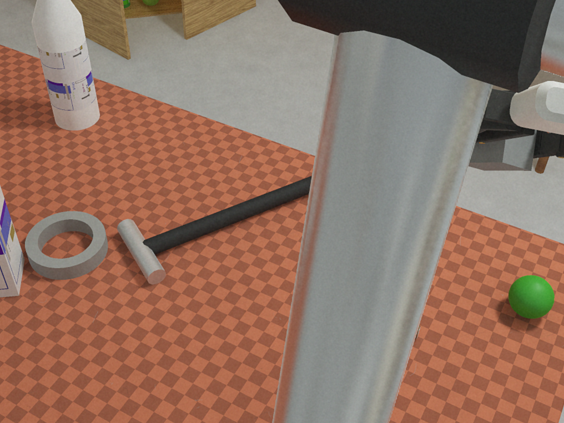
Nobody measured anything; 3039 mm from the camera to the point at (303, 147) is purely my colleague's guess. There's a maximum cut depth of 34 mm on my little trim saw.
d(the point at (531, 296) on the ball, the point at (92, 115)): 748 mm
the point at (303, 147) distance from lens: 2360 mm
